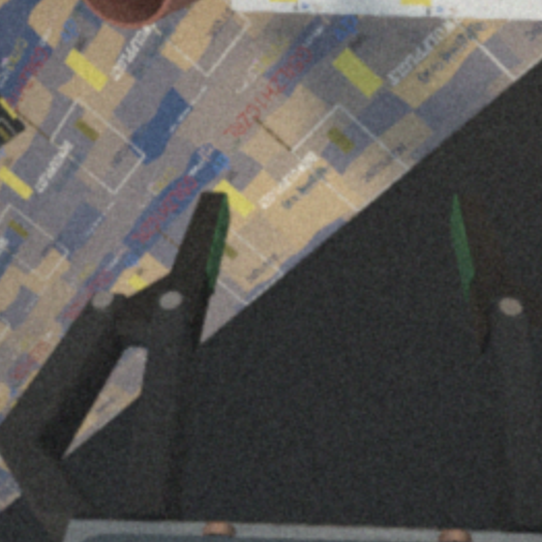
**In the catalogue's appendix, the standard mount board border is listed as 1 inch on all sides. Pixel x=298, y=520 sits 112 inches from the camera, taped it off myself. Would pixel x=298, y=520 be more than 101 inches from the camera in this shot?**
yes

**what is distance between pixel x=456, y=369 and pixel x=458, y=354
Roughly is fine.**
3 inches

